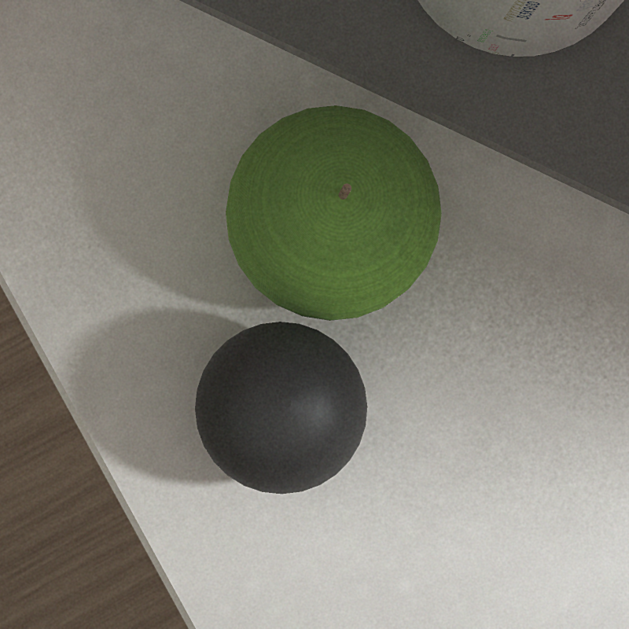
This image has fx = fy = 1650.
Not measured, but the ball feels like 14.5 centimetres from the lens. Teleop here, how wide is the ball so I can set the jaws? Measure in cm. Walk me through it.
Distance from the camera ≈ 46.8 cm
Edges: (220, 468), (341, 347)
Apparent span = √((341 − 220)² + (468 − 347)²) = 171 px
Real span = distance from the camera × apparent span / focal length = 46.8 × 171 / 1650 = 4.9 cm
